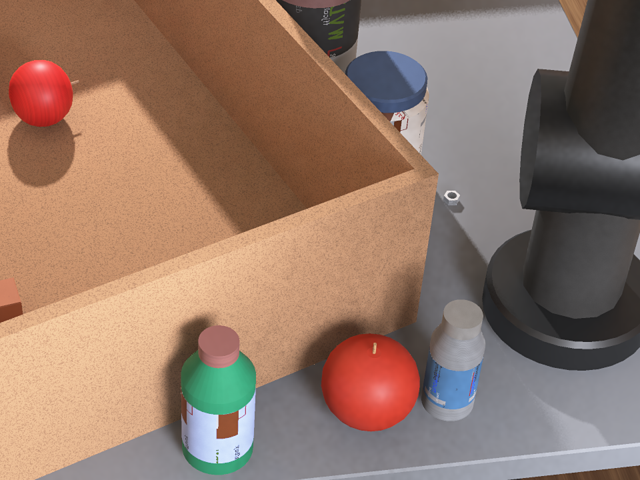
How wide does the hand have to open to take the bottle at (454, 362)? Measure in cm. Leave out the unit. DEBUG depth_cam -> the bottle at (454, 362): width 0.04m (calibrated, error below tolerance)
4
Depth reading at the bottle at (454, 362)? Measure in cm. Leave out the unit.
111.6
